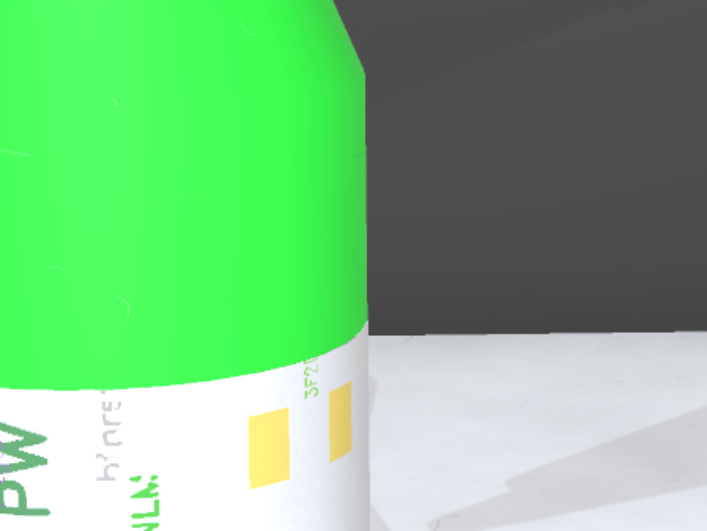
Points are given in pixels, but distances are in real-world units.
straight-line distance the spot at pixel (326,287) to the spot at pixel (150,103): 3.9 cm.
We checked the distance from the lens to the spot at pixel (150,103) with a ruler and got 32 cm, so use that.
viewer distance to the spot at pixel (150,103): 32 cm.
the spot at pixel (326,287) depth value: 34.2 cm.
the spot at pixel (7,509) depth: 33.2 cm.
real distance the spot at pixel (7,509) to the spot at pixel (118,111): 5.6 cm.
